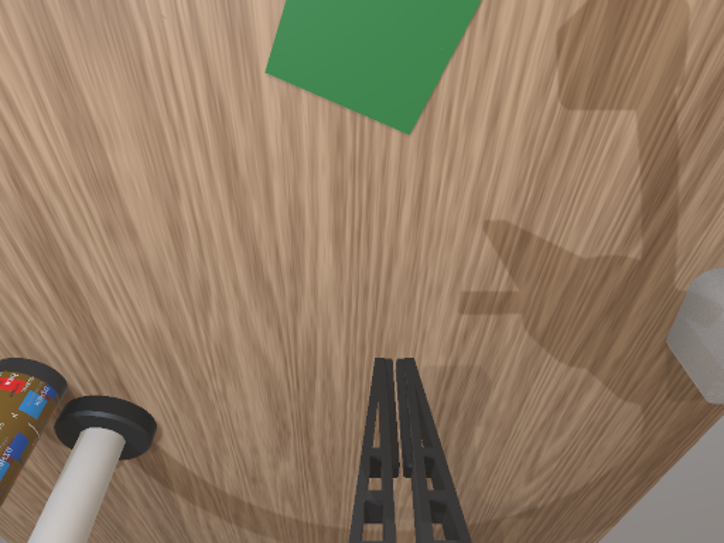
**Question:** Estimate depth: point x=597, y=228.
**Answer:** 31.9 centimeters

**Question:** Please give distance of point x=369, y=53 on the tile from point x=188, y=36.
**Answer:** 9.4 centimeters

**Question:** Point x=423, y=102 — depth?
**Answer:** 25.7 centimeters

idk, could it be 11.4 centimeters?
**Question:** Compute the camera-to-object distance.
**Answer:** 25.7 centimeters

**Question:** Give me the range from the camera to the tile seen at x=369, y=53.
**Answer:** 23.9 centimeters

